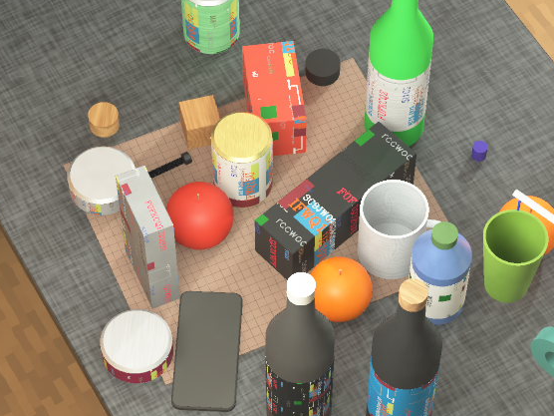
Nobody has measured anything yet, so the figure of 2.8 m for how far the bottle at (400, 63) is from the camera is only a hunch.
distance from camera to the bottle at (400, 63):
2.3 m
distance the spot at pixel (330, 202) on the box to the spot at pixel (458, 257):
0.2 m
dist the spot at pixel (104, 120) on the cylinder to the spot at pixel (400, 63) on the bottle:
0.4 m
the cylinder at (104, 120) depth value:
2.4 m
